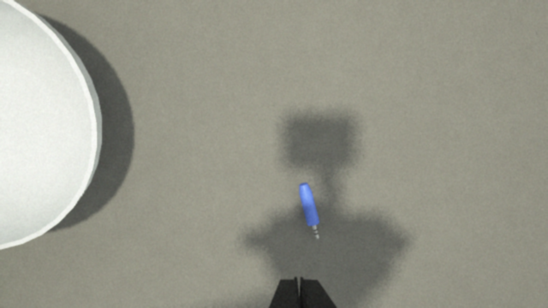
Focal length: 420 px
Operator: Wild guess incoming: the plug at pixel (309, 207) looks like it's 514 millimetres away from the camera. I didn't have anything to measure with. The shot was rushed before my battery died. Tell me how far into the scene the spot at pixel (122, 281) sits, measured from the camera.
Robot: 360 millimetres
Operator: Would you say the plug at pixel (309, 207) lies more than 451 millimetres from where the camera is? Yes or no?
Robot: no
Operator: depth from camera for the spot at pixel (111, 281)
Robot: 360 millimetres
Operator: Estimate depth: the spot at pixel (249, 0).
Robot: 312 millimetres
